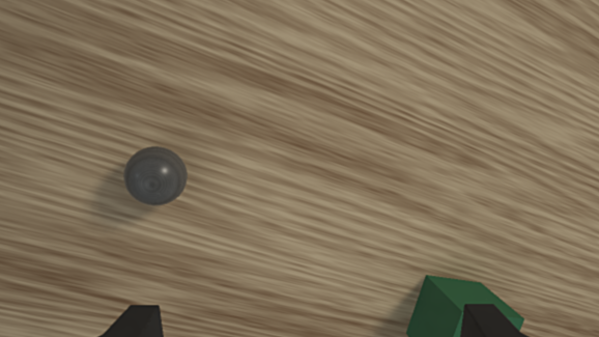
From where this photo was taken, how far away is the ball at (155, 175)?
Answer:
Around 6.4 inches
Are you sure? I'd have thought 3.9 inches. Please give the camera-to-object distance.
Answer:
Around 6.4 inches
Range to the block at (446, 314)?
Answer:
Around 8.1 inches
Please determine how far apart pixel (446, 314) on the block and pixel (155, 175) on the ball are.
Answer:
Around 6.4 inches
